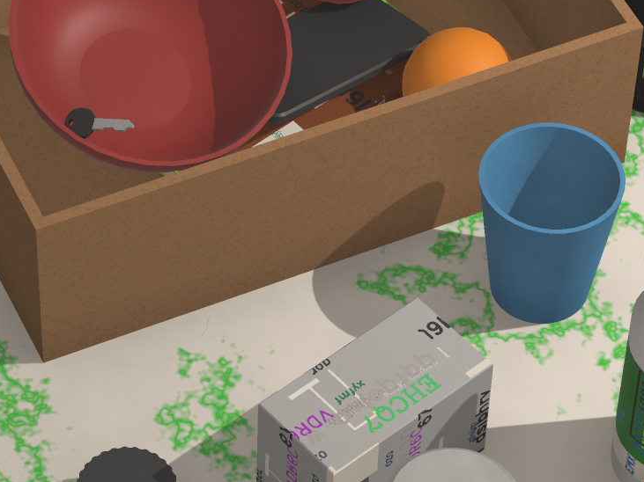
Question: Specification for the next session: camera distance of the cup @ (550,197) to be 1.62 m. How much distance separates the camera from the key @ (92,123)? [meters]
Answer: 2.01

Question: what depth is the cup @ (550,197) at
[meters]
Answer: 2.05

